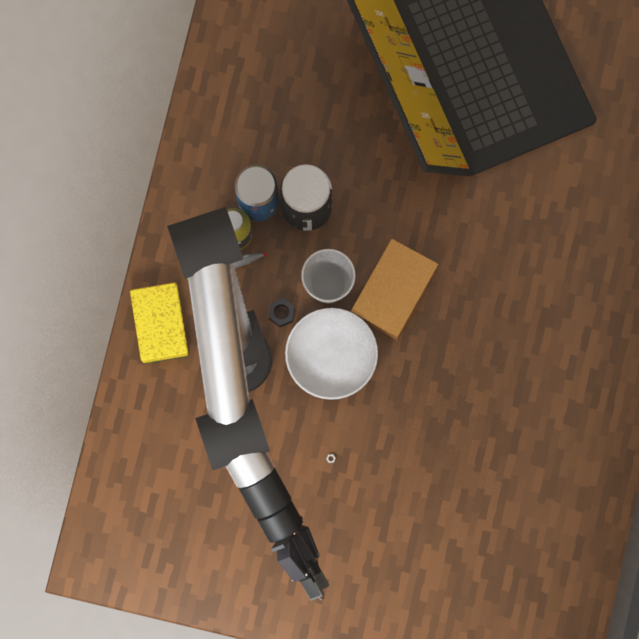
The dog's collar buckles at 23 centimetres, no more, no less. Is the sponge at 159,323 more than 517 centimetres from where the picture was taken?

nope

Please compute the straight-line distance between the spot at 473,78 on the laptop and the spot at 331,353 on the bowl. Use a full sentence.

From the spot at 473,78 on the laptop to the spot at 331,353 on the bowl it is 50 centimetres.

